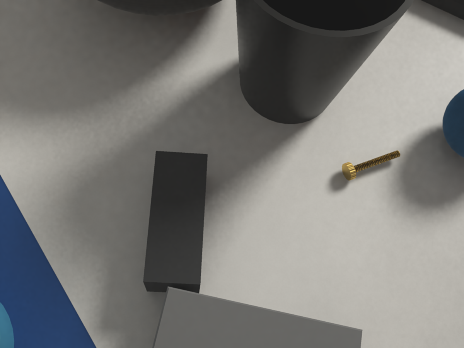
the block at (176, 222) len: 64 millimetres
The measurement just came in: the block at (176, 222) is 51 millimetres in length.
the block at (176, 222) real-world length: 51 millimetres
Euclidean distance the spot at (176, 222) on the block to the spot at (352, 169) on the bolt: 79 millimetres
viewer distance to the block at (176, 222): 192 millimetres
